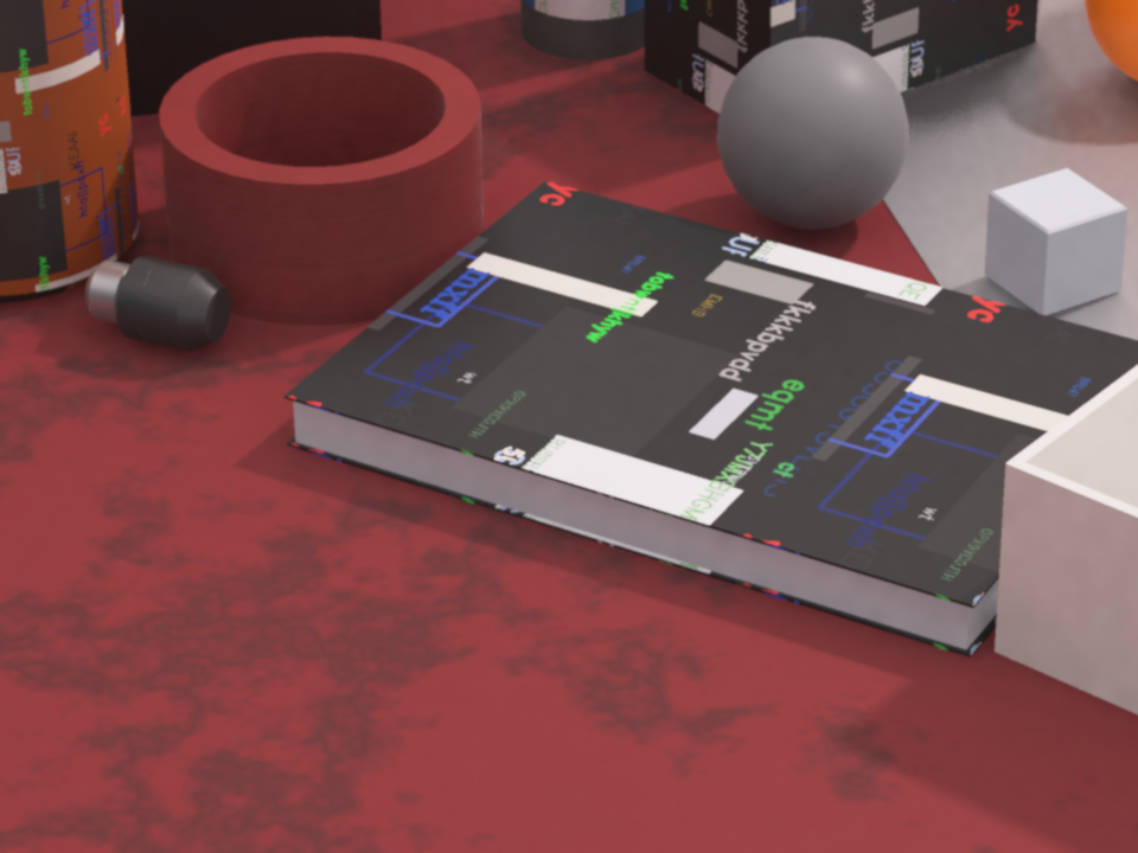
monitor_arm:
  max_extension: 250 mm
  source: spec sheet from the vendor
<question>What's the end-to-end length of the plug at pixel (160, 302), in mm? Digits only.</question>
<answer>43</answer>
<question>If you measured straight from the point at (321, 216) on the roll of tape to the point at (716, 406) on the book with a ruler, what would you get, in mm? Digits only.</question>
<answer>138</answer>
